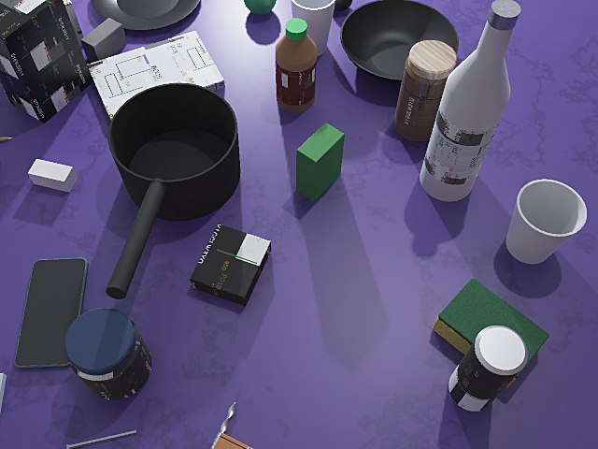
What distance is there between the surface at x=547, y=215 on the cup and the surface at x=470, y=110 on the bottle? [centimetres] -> The vector from the surface at x=547, y=215 on the cup to the surface at x=470, y=110 on the bottle has a length of 20.3cm.
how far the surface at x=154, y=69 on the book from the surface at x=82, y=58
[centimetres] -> A string stretched from the surface at x=154, y=69 on the book to the surface at x=82, y=58 would measure 10.8cm.
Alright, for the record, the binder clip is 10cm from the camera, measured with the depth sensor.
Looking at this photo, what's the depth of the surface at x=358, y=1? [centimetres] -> The depth of the surface at x=358, y=1 is 111.8cm.
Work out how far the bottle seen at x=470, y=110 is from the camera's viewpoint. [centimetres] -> The bottle seen at x=470, y=110 has a depth from the camera of 73.8cm.
